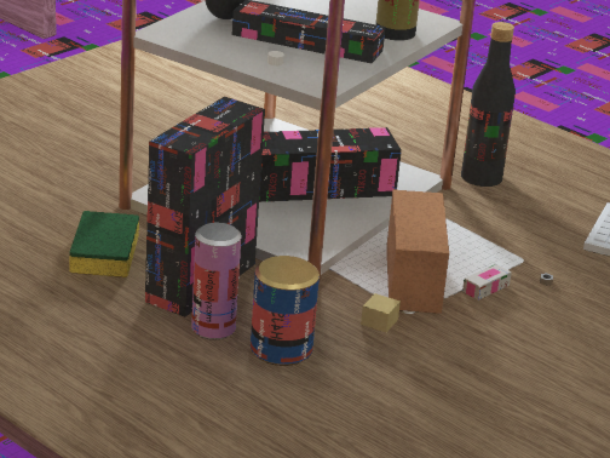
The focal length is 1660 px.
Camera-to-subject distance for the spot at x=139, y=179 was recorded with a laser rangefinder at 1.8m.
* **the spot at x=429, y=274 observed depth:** 1.58m.
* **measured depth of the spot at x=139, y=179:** 1.8m.
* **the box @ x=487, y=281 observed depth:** 1.63m.
